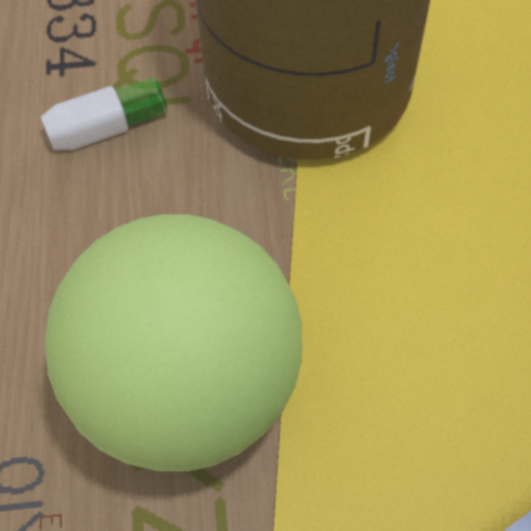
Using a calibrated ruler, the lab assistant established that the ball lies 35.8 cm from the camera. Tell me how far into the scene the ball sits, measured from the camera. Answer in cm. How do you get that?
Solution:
Depth = 35.8 cm (given)
Answer: 35.8 cm
